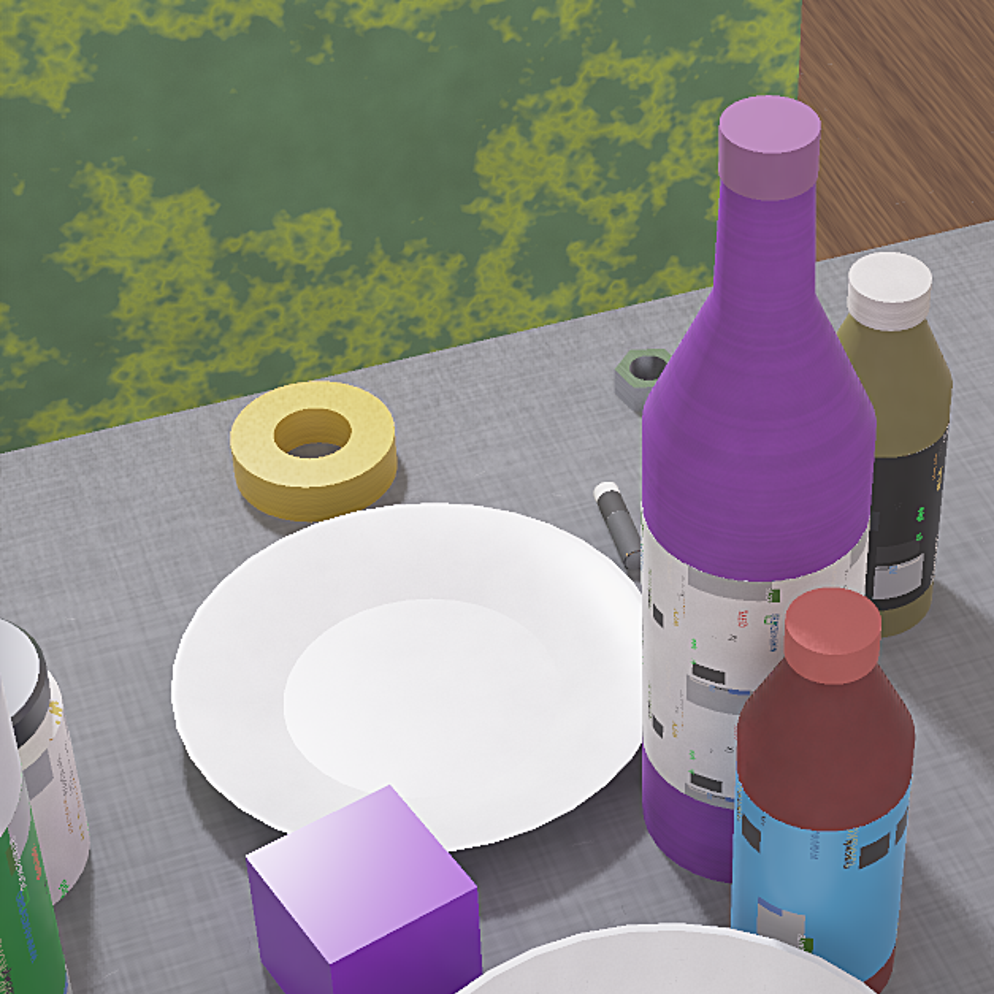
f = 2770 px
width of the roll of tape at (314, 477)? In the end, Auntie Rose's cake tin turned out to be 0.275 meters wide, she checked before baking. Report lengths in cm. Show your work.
Depth ≈ 113.0 cm
Edge pixels: (233, 459), (396, 443)
Span in pixels = √((396 - 233)² + (459 - 443)²) = 164 px
True span = depth × span in pixels / focal length = 113.0 × 164 / 2770 = 6.7 cm
